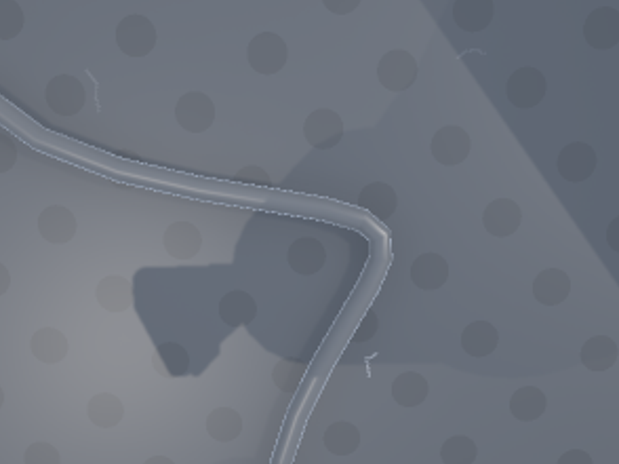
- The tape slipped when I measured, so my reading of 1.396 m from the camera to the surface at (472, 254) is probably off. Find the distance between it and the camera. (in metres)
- 0.163 m
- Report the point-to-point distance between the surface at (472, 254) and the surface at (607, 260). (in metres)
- 0.032 m
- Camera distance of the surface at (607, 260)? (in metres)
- 0.164 m
